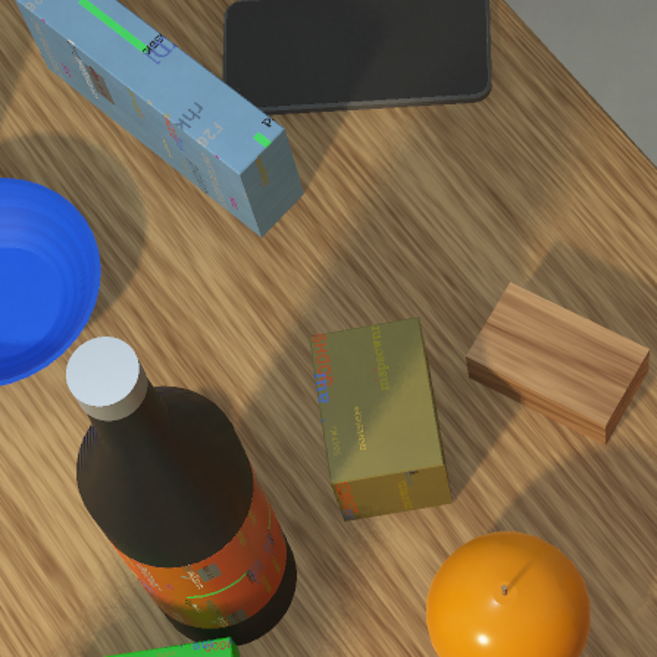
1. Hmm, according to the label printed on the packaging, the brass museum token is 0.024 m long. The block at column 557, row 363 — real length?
Approx. 0.087 m
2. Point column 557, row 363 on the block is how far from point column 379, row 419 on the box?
Approx. 0.104 m
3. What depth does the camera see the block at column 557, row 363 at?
Approx. 1.101 m
